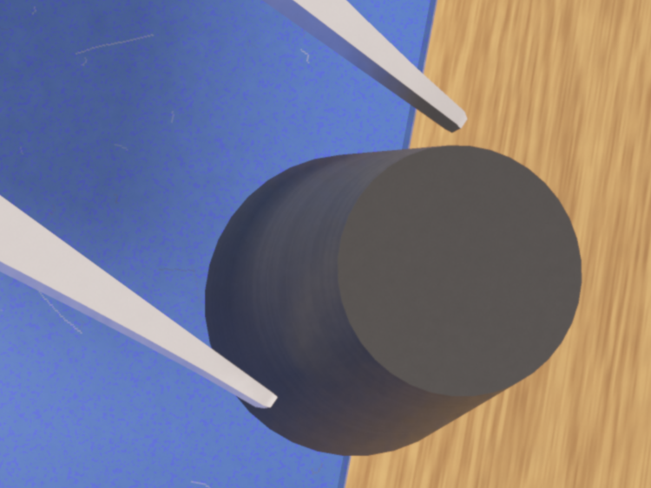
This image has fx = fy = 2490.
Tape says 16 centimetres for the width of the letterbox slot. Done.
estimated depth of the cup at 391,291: 56.6 centimetres
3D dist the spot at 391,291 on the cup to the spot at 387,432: 7.1 centimetres
